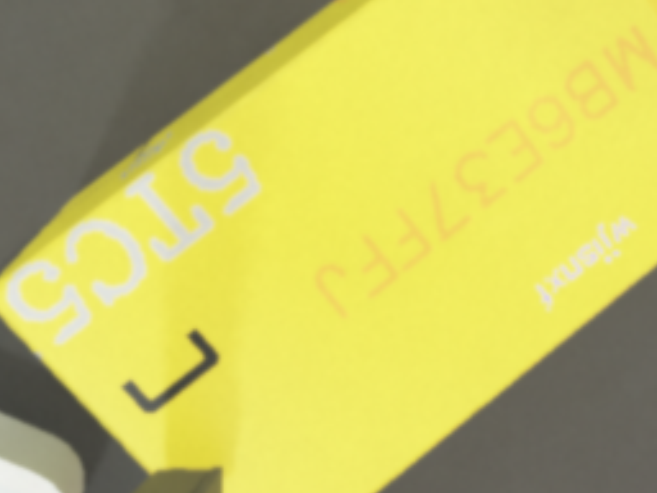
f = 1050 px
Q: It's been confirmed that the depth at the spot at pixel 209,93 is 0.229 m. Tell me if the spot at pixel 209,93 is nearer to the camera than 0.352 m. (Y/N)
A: Y
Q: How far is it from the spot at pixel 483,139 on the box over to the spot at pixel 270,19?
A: 0.085 m
